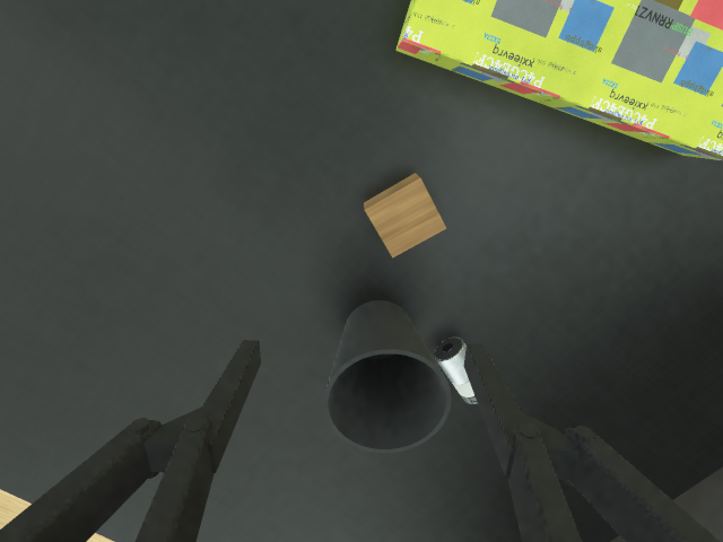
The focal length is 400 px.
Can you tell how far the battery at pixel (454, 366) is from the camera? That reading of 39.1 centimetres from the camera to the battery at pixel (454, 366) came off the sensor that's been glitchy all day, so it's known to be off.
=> 30.5 centimetres.
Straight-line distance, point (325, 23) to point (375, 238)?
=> 14 centimetres.
